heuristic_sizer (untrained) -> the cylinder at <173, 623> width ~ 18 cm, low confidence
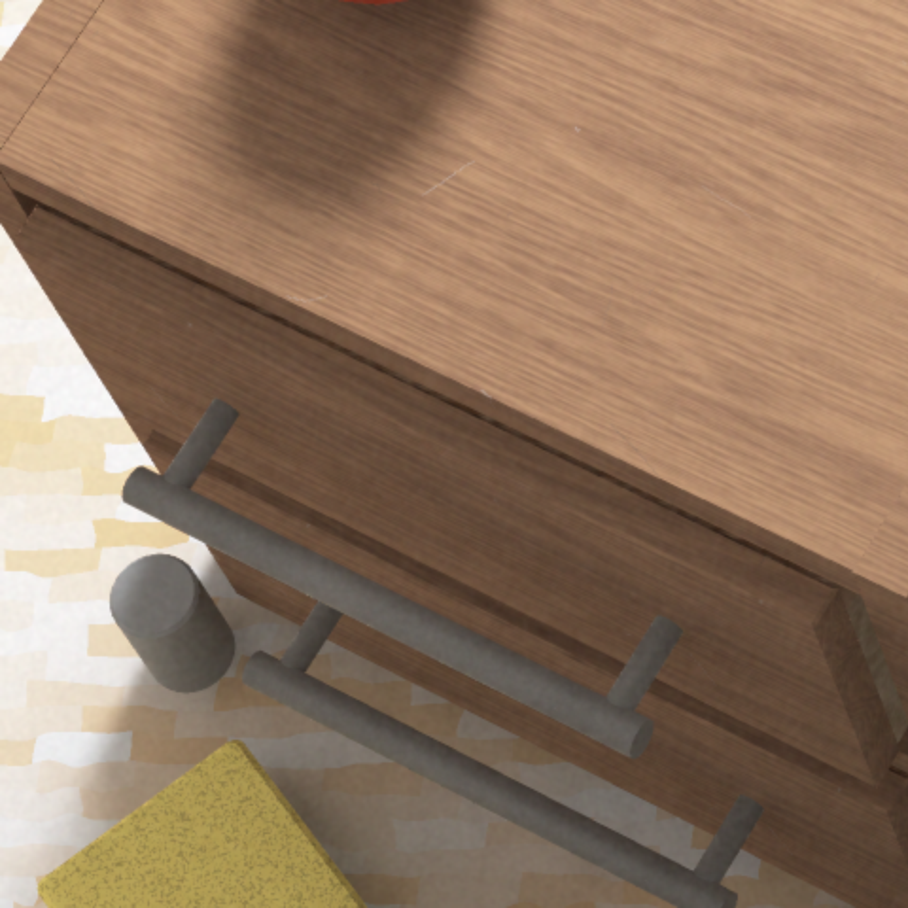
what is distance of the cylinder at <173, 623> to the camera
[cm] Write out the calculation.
Actual span ≈ 2.6 cm
Edge pixels: (135, 648), (210, 597)
Span in the image = √((210 − 135)² + (648 − 597)²) = 91 px
Focal length ≈ 5140 px
Distance = focal length × actual span / span in the image = 5140 × 2.6 / 91 = 146.9 cm
